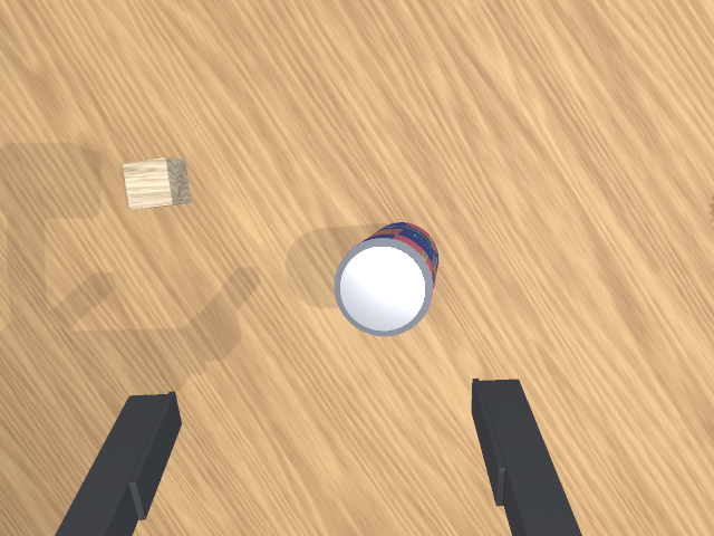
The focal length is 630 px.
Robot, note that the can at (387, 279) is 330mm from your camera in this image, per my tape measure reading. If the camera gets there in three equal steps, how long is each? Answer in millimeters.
It works out to 110 millimetres.
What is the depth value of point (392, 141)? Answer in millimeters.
Depth: 453 millimetres.
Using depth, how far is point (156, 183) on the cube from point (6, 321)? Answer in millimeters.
It comes to 195 millimetres.
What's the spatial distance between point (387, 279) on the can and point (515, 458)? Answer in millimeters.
218 millimetres
